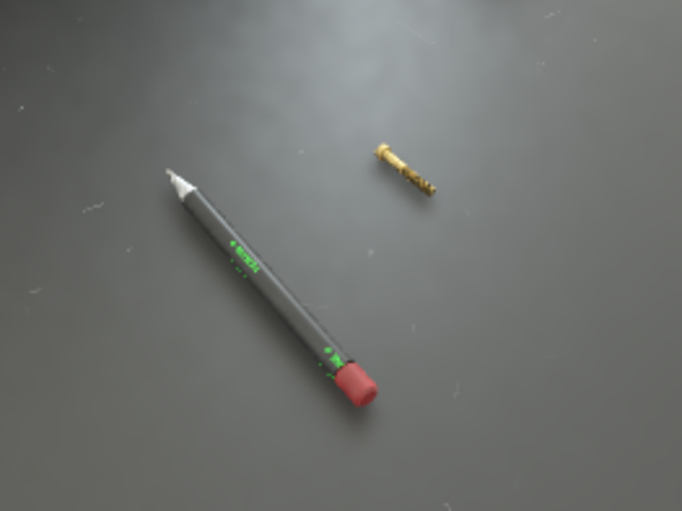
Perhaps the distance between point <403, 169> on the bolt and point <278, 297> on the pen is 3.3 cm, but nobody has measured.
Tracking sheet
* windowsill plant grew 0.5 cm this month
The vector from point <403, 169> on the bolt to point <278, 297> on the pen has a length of 8.6 cm.
